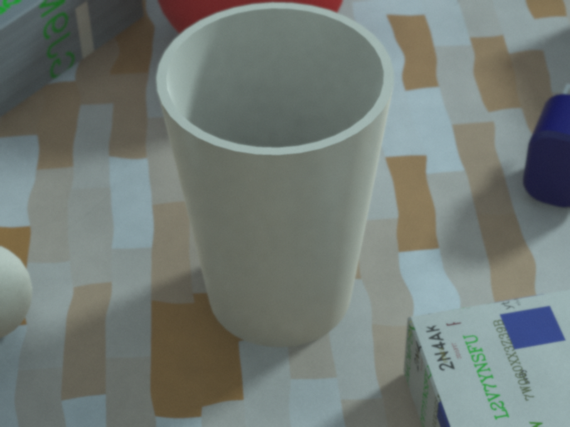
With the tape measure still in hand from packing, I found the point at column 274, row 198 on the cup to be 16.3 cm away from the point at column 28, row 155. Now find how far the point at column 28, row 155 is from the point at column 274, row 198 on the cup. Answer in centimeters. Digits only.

16.3

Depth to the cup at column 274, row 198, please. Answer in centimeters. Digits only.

40.2

